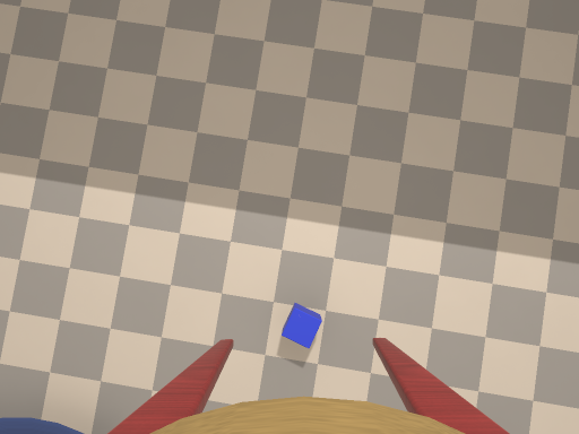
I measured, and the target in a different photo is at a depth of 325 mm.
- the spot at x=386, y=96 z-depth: 302 mm
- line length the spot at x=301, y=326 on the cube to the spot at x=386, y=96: 197 mm
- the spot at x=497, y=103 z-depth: 299 mm
